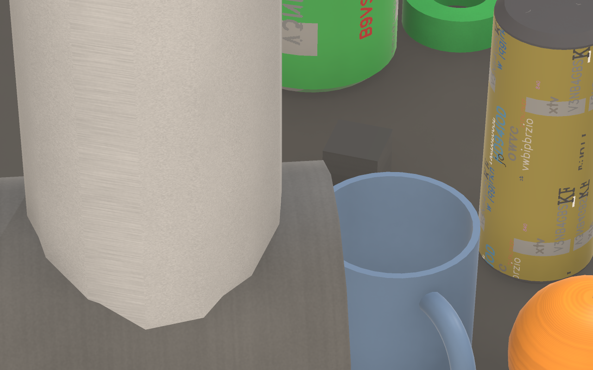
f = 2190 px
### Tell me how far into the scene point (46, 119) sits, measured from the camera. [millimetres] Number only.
585

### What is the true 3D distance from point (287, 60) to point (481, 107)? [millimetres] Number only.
99

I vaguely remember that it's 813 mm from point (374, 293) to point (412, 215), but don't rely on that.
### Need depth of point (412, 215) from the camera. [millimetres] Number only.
930

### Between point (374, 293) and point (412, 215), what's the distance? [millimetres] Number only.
68

